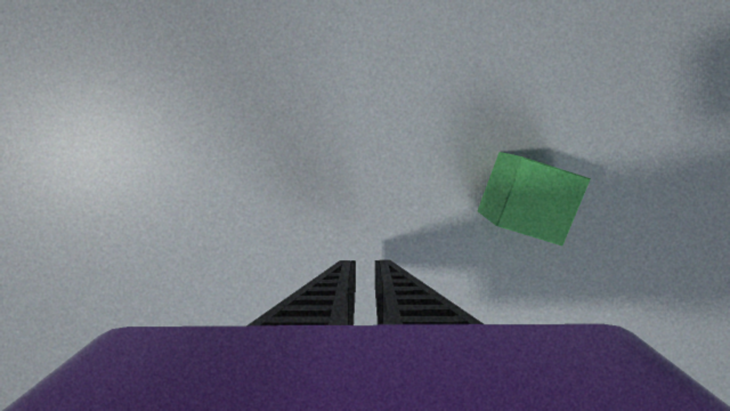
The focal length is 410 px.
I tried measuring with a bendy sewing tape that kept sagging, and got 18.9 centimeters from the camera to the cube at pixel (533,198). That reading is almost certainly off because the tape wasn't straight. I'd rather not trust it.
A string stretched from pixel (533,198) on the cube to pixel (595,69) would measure 6.5 centimeters.
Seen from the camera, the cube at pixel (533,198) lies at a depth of 15.3 centimeters.
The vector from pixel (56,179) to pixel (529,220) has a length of 19.6 centimeters.
